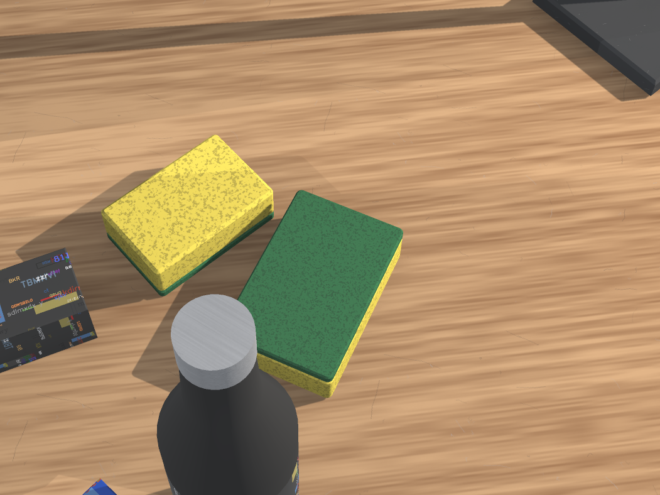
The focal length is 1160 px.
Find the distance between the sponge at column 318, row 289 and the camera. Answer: I'd say 25.5 inches.
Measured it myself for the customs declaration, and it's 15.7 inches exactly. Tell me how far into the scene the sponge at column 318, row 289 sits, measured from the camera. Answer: You said it's 15.7 inches.
